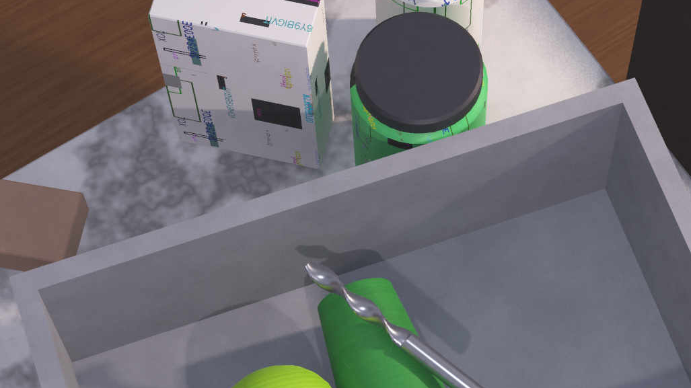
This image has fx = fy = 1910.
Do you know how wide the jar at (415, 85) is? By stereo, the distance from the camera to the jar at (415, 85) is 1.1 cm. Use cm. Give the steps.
1.1 cm can't be right, so I'll go by the picture.
Depth ≈ 112.0 cm
Endpoints: (351, 98), (481, 57)
Span in the image = √((481 - 351)² + (98 - 57)²) = 136 px
Physical span = depth × span in the image / focal length = 112.0 × 136 / 1910 = 8.0 cm
